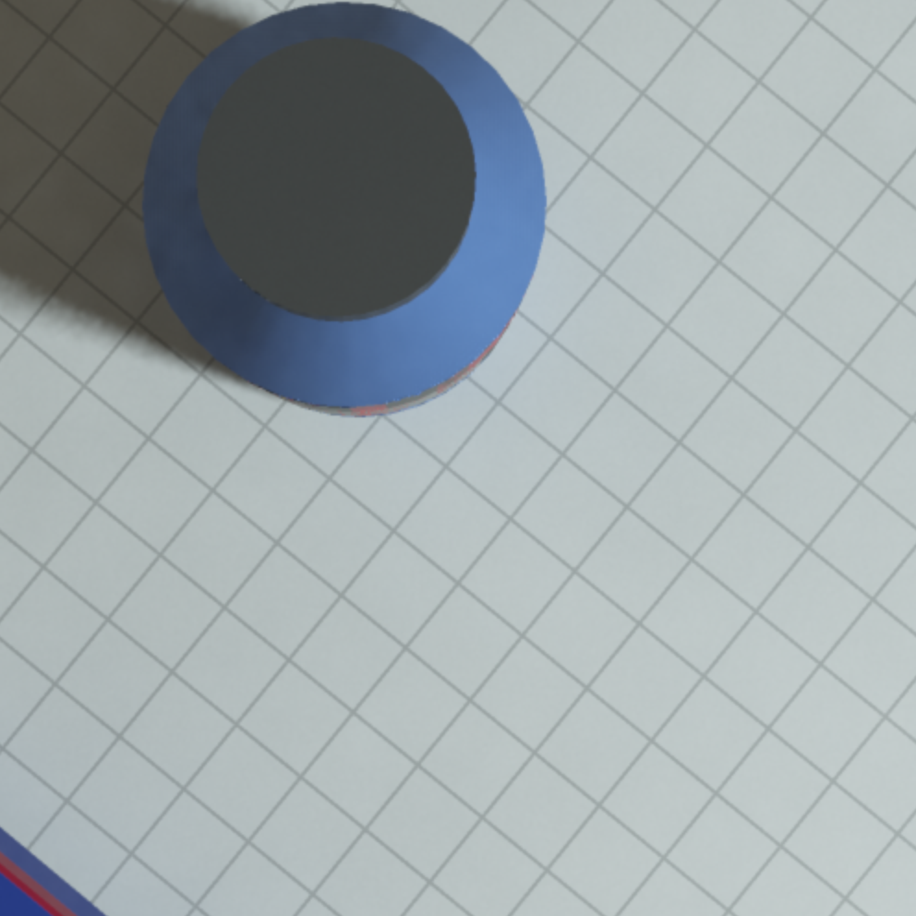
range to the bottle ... 38 centimetres.
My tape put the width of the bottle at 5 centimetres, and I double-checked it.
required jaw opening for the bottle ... 5 centimetres.
